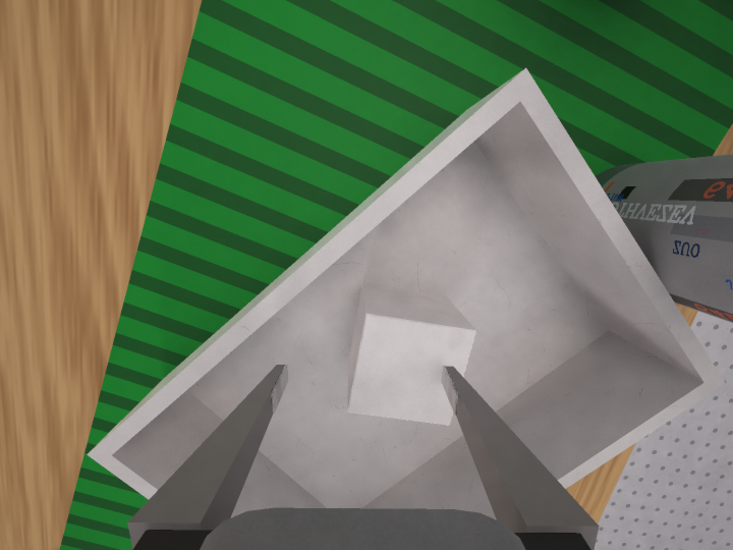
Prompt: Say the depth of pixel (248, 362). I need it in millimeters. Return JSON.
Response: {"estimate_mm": 203}

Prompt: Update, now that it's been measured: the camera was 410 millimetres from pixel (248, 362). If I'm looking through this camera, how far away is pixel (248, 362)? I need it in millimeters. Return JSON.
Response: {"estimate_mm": 410}

